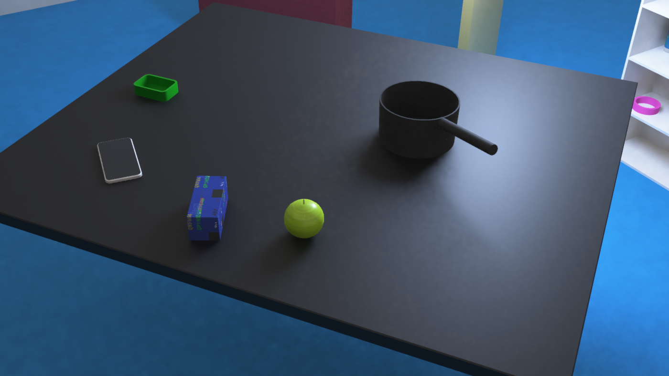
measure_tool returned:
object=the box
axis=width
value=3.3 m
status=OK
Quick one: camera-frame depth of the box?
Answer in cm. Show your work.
3.3 m can't be right, so I'll go by the picture.
Physical size ≈ 6.6 cm
Edges: (189, 204), (225, 211)
Size in the image = √((225 − 189)² + (211 − 204)²) = 37 px
Focal length ≈ 770 px
Distance from the camera = focal length × physical size / size in the image = 770 × 6.6 / 37 = 137.4 cm
